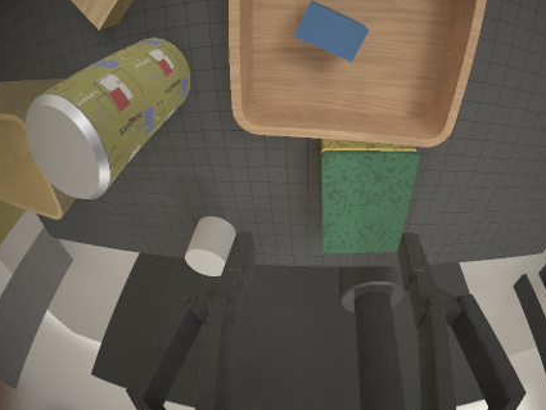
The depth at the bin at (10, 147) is 12 inches.
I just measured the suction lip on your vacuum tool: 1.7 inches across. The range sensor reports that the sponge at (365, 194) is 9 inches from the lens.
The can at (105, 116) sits 5 inches from the camera.
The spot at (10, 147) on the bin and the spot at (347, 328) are 27 inches apart.
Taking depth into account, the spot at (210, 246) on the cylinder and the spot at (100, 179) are 7 inches apart.
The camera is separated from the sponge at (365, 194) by 9 inches.
